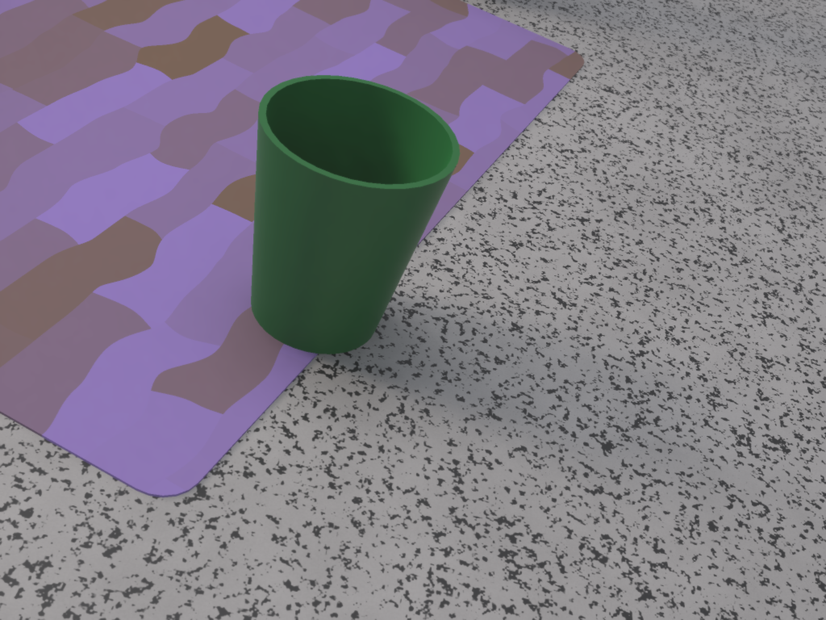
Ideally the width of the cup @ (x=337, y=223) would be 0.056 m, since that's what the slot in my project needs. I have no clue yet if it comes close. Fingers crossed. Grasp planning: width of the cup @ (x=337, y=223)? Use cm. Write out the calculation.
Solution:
Depth ≈ 46.2 cm
Opposite edges: (254, 211), (430, 218)
Size in the image = √((430 − 254)² + (218 − 211)²) = 176 px
Focal length ≈ 1150 px
Physical size = depth × size in the image ÷ focal length = 46.2 × 176 ÷ 1150 = 7.1 cm
